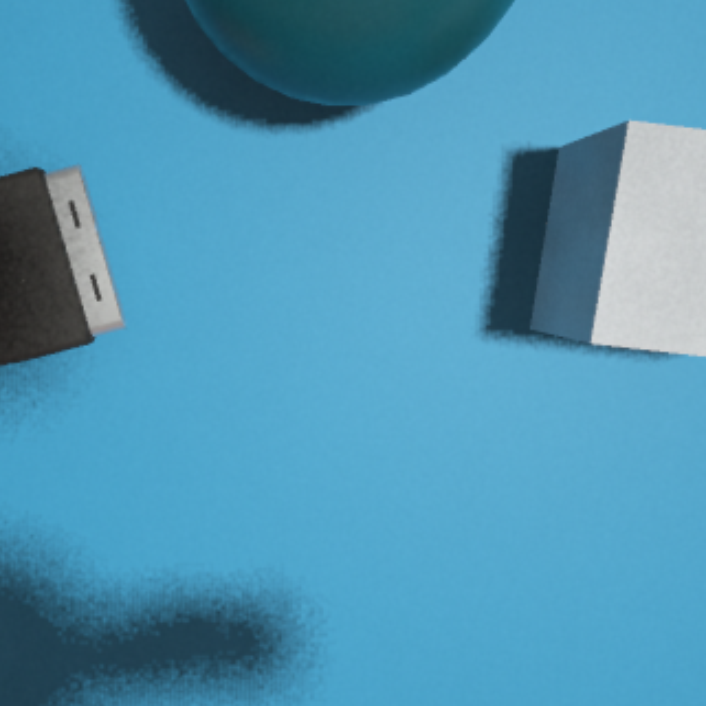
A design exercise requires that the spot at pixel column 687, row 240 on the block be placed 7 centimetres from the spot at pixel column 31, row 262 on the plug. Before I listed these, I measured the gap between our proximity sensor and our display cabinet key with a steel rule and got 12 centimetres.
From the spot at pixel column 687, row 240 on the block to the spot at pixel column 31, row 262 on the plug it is 11 centimetres.
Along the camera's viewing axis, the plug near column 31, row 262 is 18 centimetres out.
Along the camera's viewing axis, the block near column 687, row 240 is 16 centimetres out.
